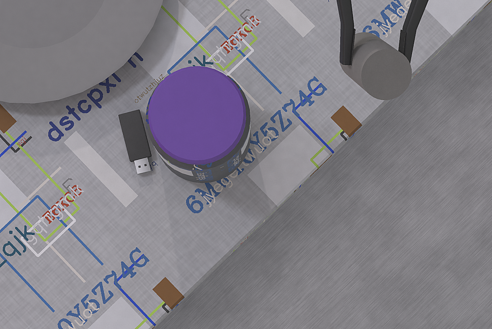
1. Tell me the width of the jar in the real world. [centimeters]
Approx. 8.1 cm.
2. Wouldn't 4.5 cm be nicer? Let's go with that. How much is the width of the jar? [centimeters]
Approx. 8.1 cm.
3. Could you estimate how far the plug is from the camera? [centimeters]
Approx. 121.3 cm.
